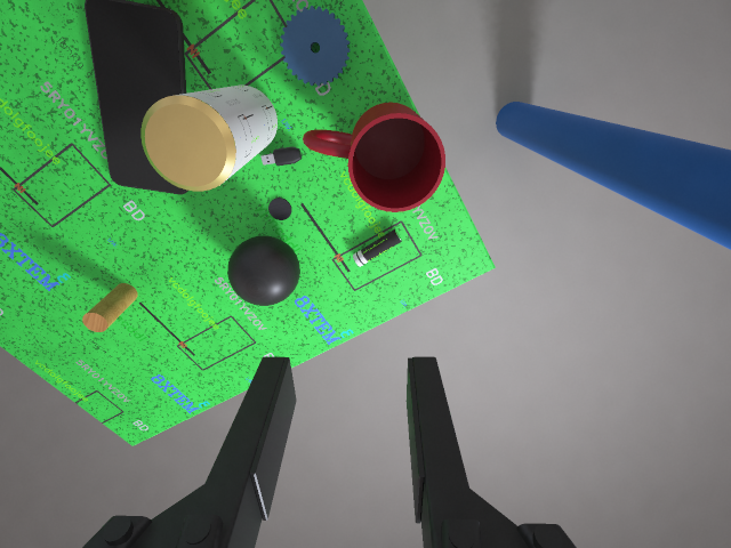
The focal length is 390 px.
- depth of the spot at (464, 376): 56.9 in
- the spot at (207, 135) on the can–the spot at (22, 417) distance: 75.9 in
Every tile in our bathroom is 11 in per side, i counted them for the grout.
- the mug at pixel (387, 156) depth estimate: 13.8 in
